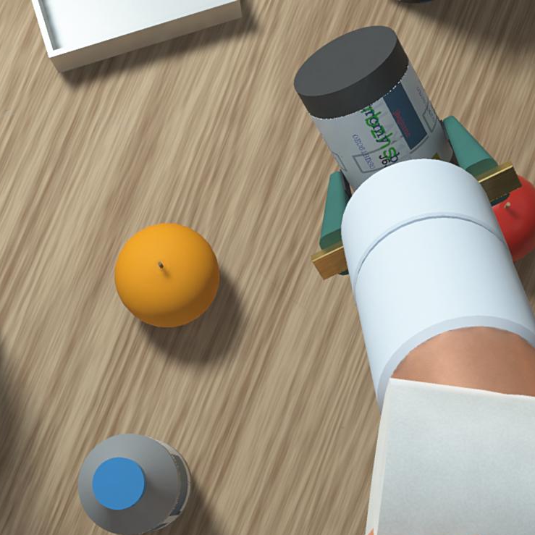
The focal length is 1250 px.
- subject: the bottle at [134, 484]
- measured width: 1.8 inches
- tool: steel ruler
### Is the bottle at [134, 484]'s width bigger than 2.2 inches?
no

